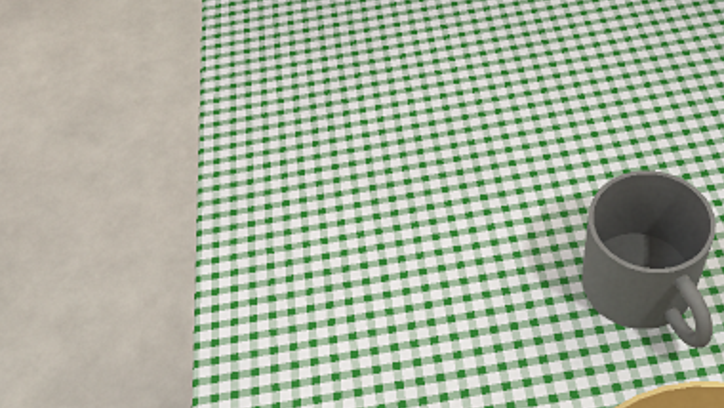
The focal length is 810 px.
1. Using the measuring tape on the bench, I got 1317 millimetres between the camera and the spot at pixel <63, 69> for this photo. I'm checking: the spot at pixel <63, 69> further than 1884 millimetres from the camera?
Nope.
